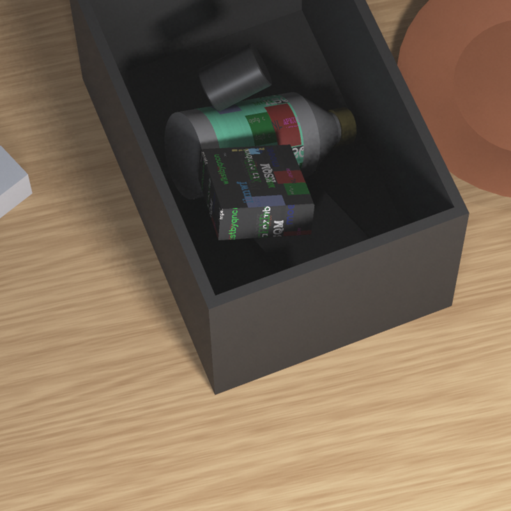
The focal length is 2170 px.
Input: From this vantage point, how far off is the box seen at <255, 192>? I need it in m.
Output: The camera sees the box seen at <255, 192> at a depth of 1.6 m.
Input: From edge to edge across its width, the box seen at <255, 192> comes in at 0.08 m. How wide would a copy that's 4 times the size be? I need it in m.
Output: It works out to 0.32 m.
